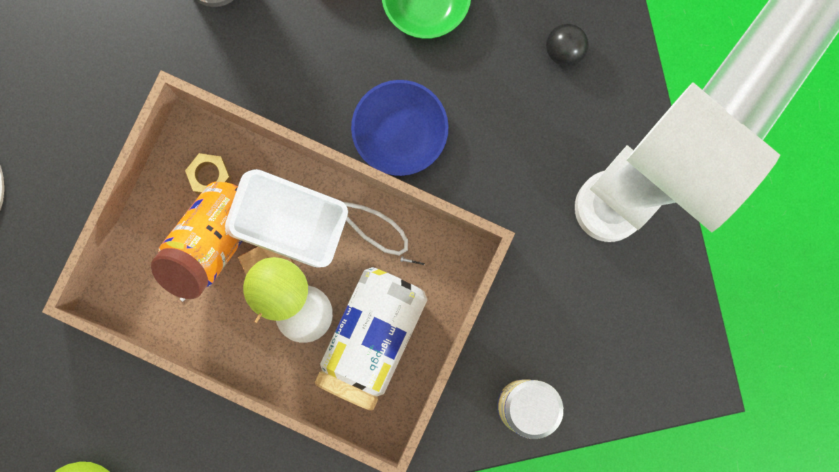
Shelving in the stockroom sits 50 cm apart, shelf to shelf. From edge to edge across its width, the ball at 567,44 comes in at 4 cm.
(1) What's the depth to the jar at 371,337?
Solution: 127 cm
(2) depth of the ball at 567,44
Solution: 133 cm
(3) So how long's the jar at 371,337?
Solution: 12 cm
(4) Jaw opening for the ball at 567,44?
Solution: 4 cm
